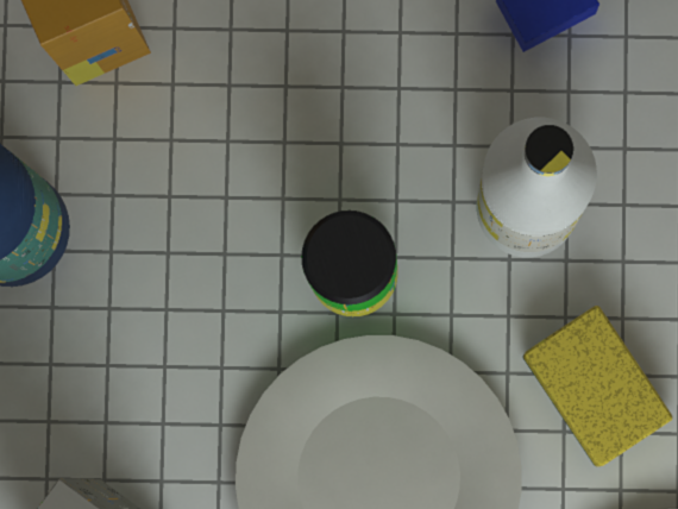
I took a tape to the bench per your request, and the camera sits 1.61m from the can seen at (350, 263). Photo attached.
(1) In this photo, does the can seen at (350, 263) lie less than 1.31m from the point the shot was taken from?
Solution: No.
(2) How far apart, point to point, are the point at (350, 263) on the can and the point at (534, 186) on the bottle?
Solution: 0.17m.
